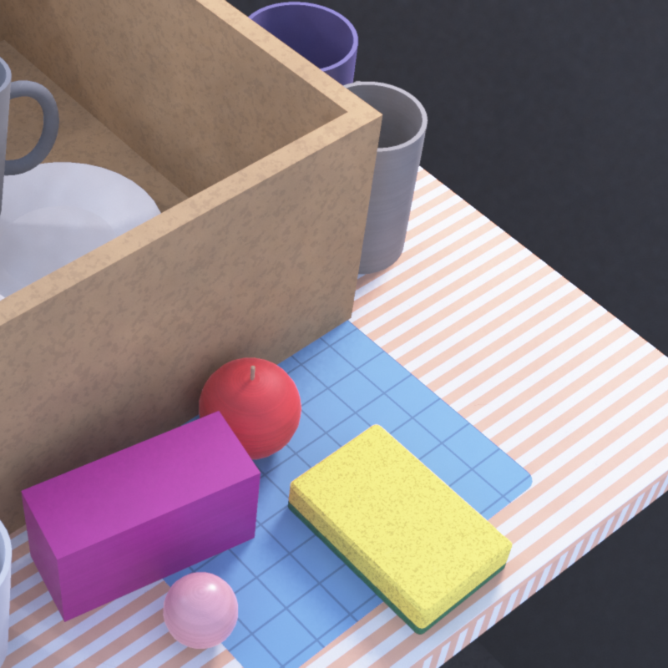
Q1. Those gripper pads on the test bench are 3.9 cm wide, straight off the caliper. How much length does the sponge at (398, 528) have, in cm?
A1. 11.1

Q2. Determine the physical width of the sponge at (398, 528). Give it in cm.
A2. 7.4

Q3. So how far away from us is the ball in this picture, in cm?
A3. 68.6

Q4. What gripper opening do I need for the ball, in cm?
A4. 3.8

